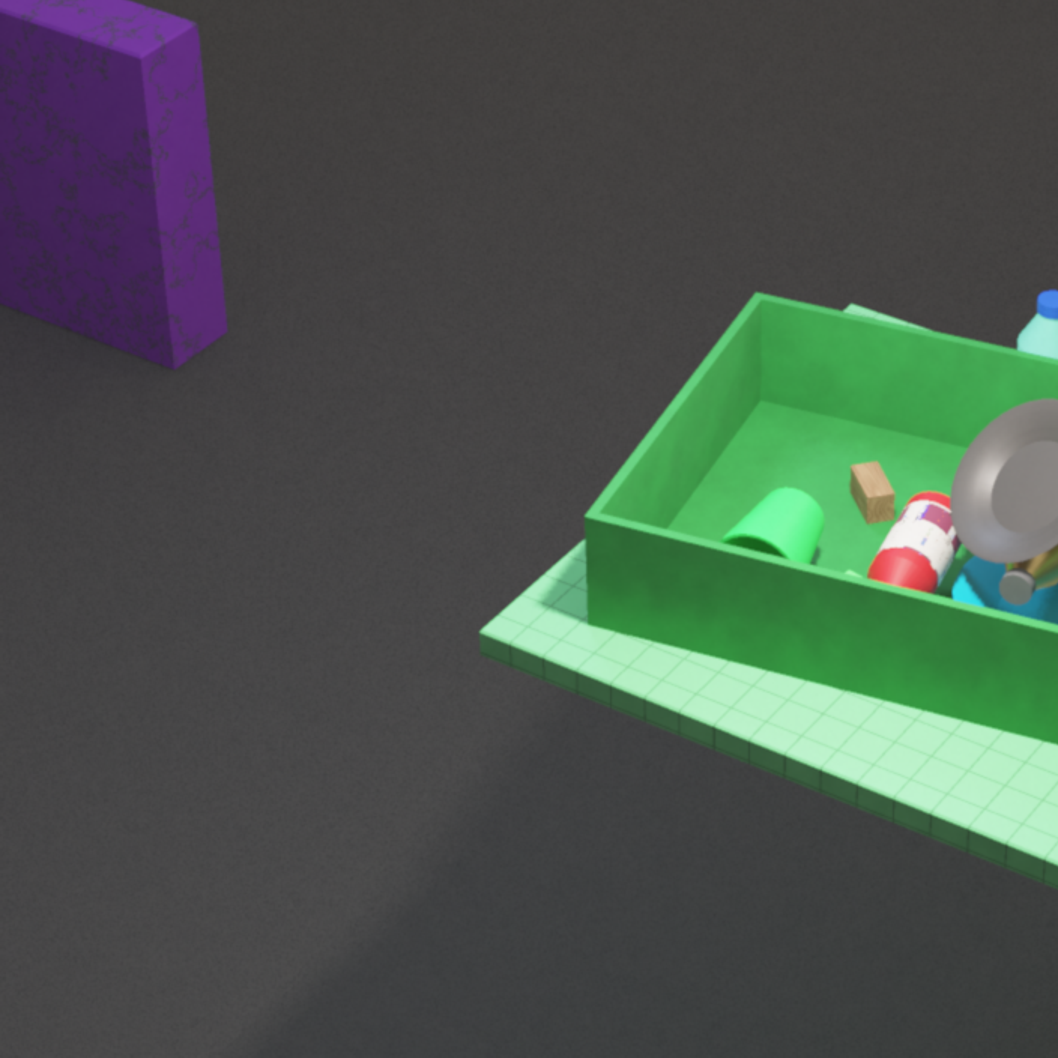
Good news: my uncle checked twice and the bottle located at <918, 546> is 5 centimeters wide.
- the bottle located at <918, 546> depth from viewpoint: 261 centimeters
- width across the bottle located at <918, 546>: 5 centimeters
